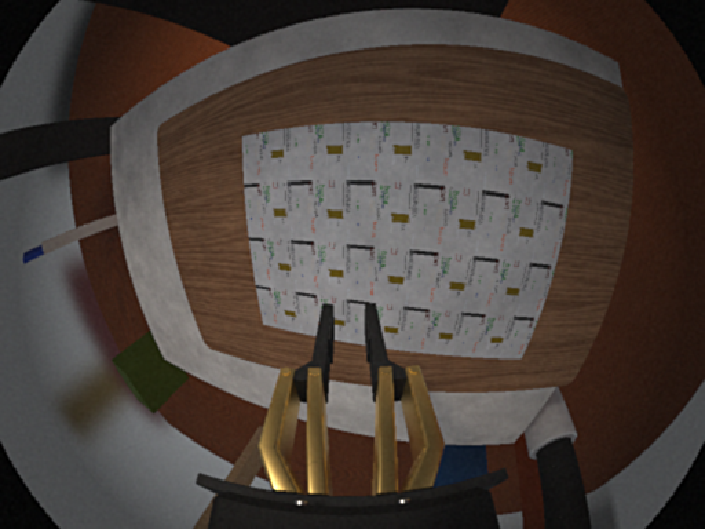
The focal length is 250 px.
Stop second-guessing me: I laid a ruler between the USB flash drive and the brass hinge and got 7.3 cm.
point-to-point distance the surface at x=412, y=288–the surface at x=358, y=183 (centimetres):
10
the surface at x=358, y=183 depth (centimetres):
18.9
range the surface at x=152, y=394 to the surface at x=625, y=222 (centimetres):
267.6
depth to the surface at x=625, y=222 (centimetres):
12.7
